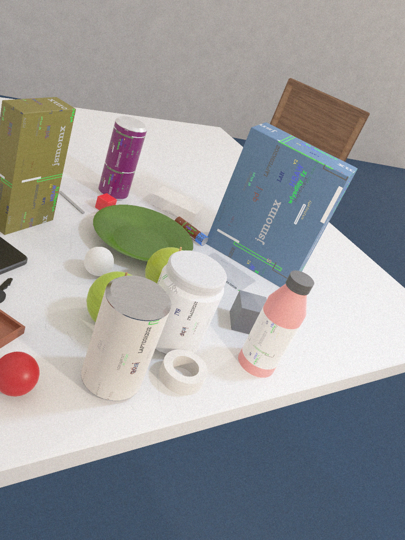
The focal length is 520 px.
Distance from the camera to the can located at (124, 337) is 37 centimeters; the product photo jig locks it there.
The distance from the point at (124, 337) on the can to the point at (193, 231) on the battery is 30 centimeters.
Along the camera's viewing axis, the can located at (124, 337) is 37 centimeters out.
